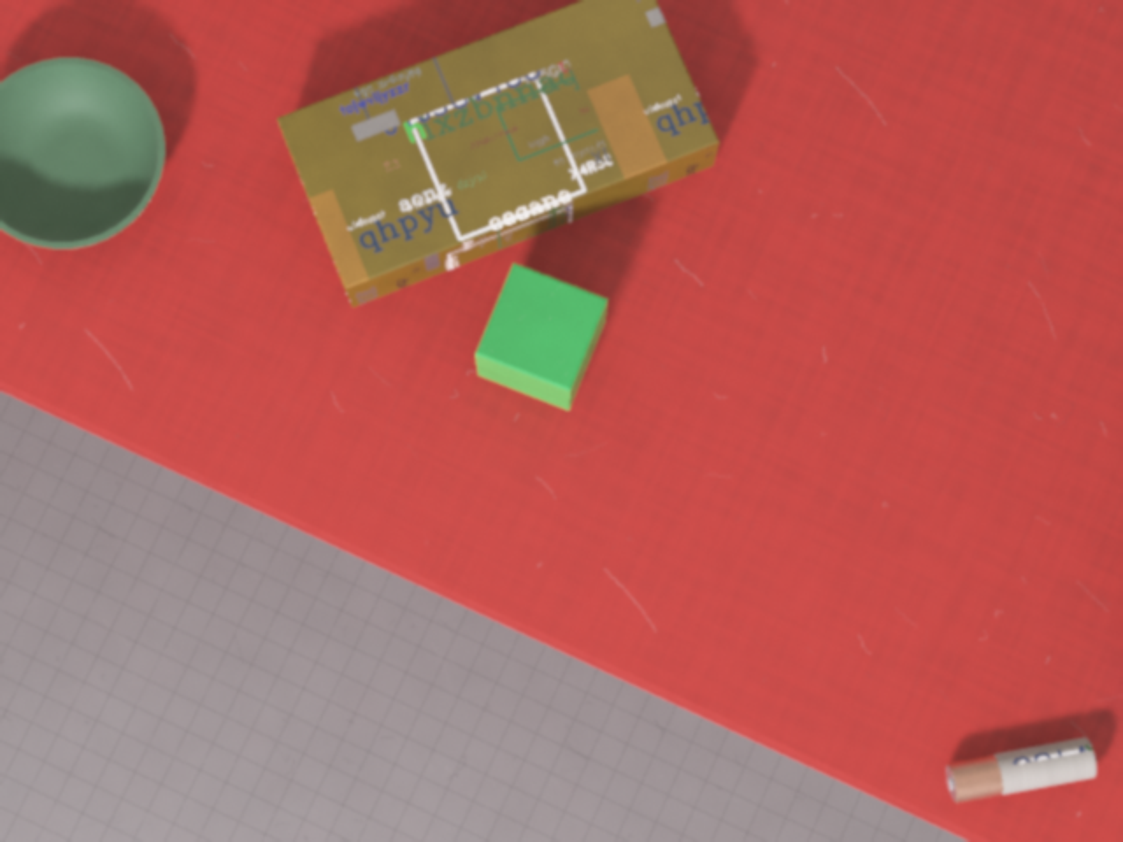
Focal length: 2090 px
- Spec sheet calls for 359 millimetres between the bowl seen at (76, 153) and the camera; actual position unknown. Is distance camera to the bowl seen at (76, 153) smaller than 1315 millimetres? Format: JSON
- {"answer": true}
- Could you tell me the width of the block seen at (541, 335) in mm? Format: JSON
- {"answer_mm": 48}
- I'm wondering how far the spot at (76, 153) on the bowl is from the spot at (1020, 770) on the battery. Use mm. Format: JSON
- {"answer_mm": 531}
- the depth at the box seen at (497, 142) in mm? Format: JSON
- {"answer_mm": 977}
